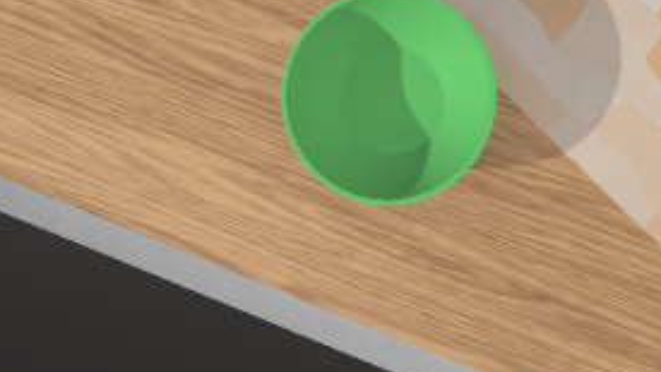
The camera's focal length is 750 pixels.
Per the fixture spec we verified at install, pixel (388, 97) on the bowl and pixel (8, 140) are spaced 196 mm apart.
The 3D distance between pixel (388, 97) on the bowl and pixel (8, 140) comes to 196 mm.
